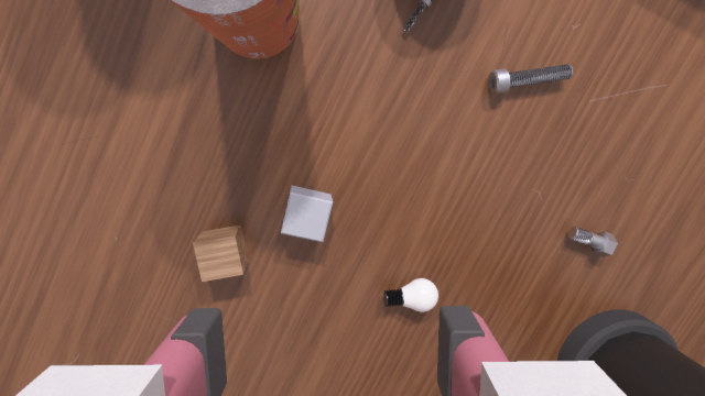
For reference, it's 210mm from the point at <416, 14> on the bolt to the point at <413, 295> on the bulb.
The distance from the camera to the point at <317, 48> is 314mm.
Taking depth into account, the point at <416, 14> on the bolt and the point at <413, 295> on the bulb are 210mm apart.
